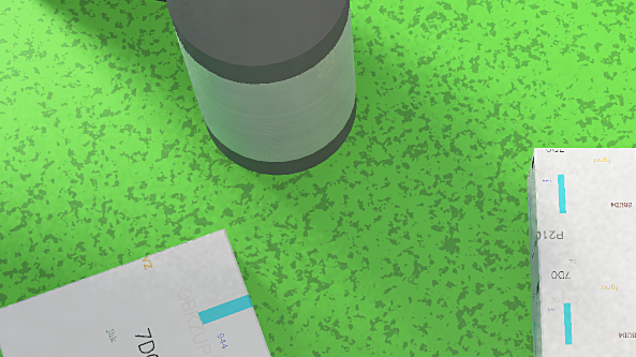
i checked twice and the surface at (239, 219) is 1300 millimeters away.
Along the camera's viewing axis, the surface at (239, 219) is 1300 millimeters out.
